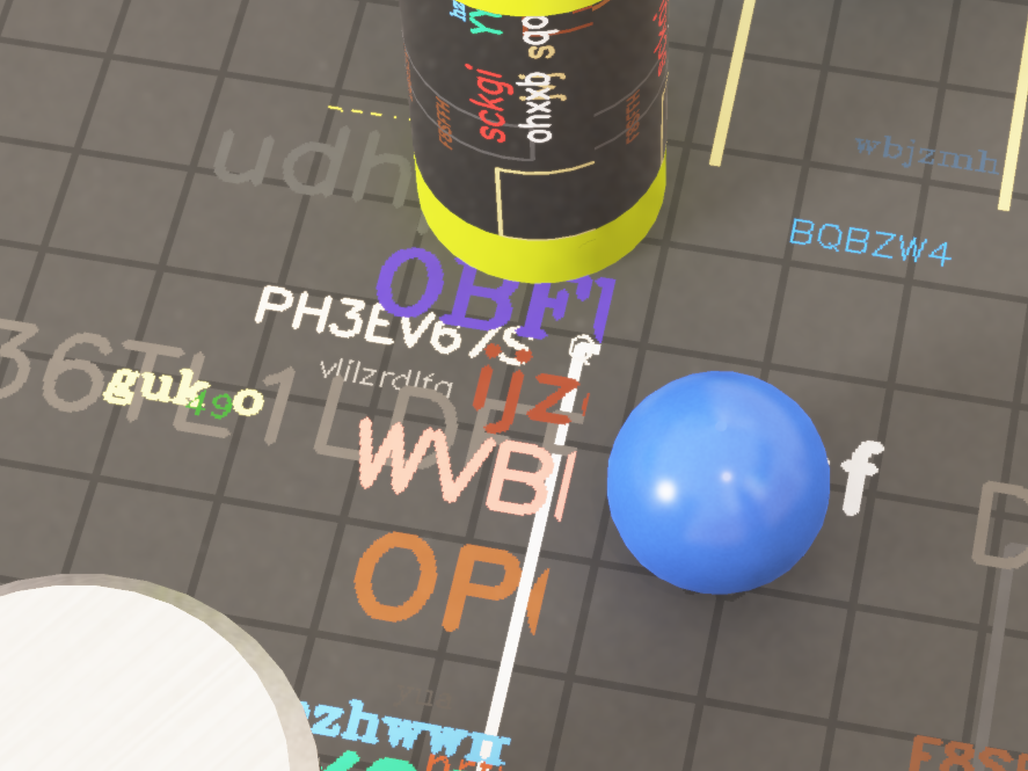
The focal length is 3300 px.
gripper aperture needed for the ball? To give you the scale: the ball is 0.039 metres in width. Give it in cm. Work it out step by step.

Actual span = 3.9 cm (from the question)
Answer: 3.9 cm
